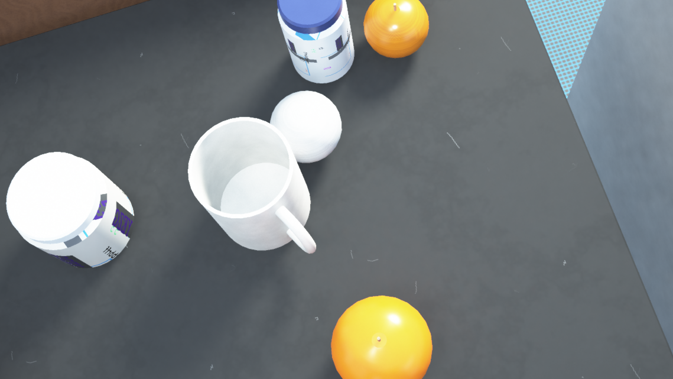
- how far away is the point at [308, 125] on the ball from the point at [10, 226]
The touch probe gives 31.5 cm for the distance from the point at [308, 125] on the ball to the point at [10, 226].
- 31.5 cm
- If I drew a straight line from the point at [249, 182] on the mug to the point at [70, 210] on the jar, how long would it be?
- ~17.1 cm
